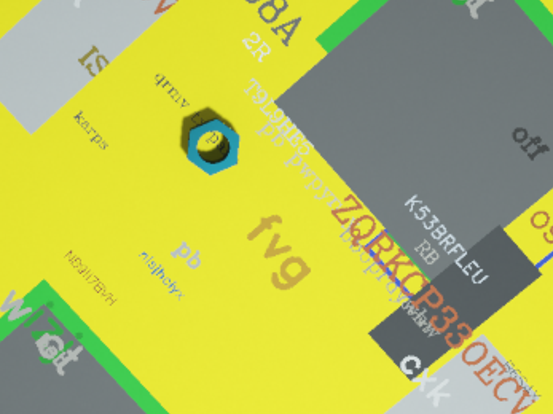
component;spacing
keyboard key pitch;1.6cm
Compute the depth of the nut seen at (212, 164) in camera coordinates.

It's about 29.1cm away.

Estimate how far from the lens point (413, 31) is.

About 30cm from the camera.

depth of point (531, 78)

Depth: 30.7cm.

